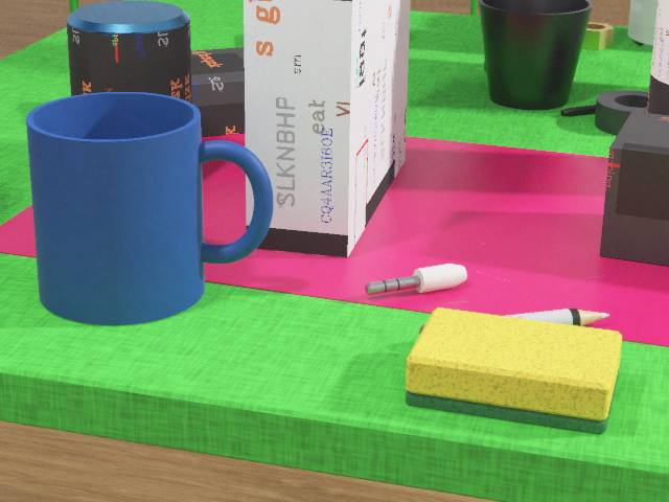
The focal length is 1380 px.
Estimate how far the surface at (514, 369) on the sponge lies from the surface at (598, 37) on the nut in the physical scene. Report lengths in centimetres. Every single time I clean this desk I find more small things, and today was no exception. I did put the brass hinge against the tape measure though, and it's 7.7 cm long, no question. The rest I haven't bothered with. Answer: 68.2 centimeters
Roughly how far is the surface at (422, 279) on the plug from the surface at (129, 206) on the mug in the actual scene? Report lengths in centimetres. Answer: 15.9 centimeters
